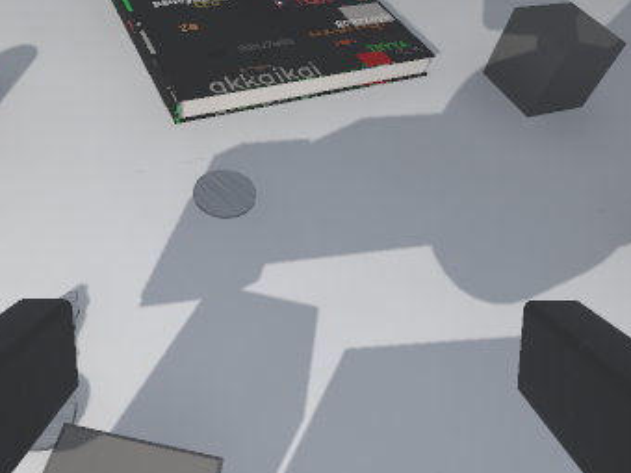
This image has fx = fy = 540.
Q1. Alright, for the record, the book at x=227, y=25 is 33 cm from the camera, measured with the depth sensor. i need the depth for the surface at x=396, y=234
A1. 26.9 cm

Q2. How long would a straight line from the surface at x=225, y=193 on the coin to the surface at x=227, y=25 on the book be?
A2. 13.2 cm

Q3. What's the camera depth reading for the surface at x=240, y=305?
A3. 22.8 cm

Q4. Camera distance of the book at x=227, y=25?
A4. 33 cm

